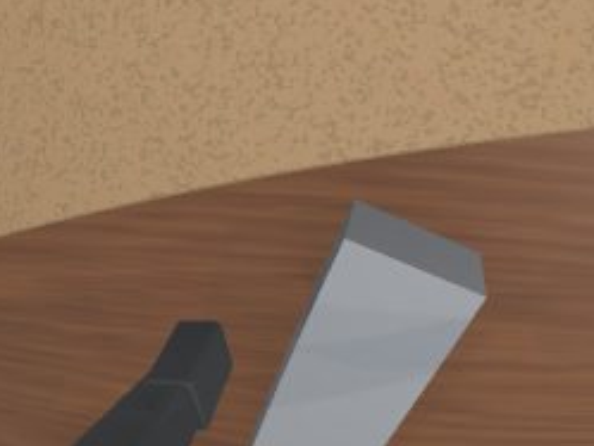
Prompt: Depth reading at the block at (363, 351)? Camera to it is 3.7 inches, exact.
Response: 3.7 inches

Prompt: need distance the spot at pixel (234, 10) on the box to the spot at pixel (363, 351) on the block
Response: 2.3 inches

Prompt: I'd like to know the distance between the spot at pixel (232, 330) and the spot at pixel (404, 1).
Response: 3.1 inches

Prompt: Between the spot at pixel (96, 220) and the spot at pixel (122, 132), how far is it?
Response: 1.6 inches

